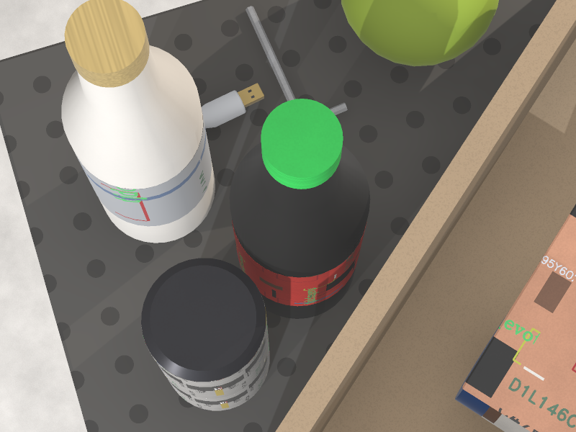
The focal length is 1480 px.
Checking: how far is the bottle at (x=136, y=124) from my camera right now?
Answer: approximately 60.3 cm
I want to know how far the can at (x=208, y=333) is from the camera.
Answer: approximately 62.2 cm
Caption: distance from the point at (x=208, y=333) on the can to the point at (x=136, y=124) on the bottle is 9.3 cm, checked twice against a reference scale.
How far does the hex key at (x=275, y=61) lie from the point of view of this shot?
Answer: approximately 78.9 cm
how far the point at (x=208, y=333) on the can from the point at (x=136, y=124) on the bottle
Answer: 9.3 cm
